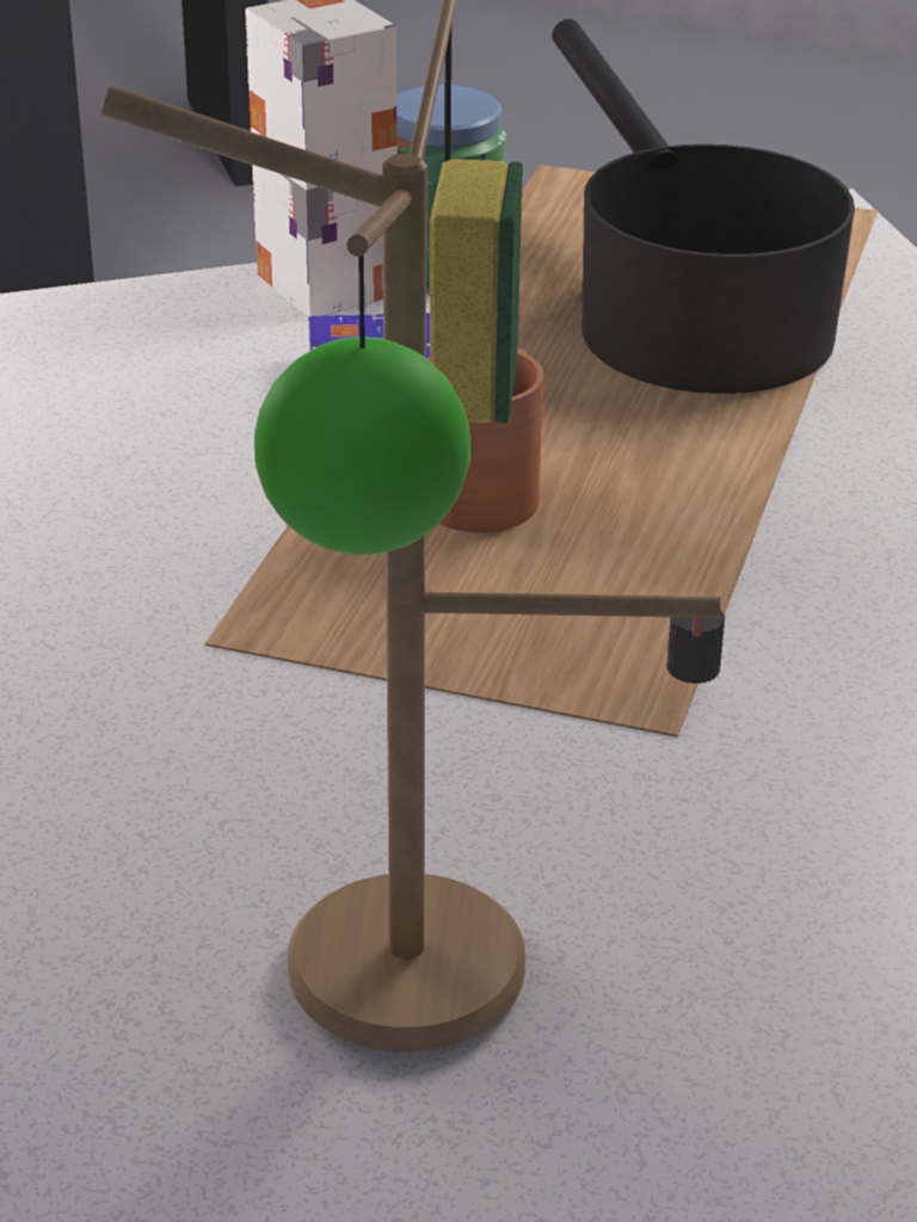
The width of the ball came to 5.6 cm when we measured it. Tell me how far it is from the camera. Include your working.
Actual size = 5.6 cm (given)
Edge pixels: (254, 446), (469, 446)
Size in the image = 469 − 254 = 215 px
Focal length ≈ 2280 px
Distance = focal length × actual size / size in the image = 2280 × 5.6 / 215 = 59.4 cm
